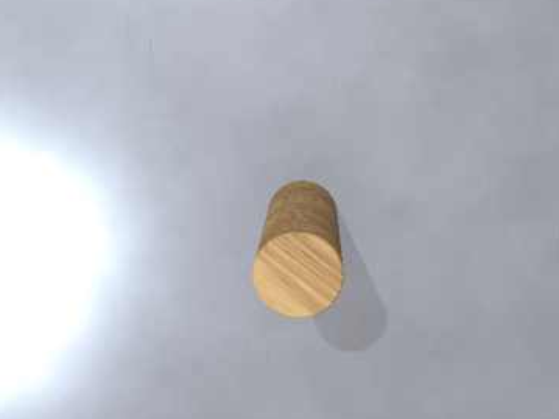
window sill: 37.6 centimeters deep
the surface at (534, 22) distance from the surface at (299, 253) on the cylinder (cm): 15.4
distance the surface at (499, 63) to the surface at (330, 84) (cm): 7.6
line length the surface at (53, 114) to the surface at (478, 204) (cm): 20.3
